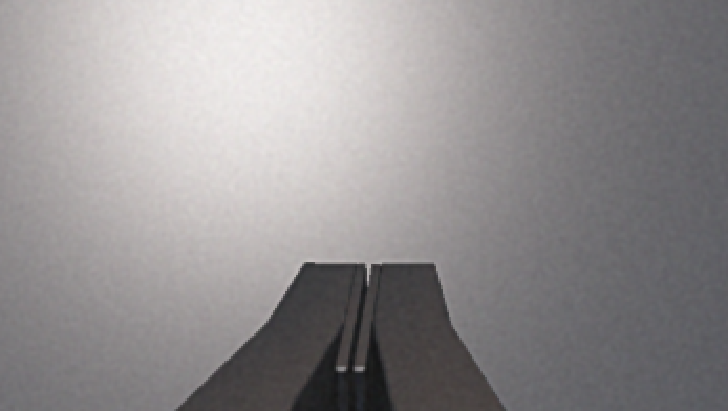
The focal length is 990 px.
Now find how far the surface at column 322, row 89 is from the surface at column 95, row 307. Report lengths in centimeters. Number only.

5.2

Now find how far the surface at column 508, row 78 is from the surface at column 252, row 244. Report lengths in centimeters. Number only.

5.5

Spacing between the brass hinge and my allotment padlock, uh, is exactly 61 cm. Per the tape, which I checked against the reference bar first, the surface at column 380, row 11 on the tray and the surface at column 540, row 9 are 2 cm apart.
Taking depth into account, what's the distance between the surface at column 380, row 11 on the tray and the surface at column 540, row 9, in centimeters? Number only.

2

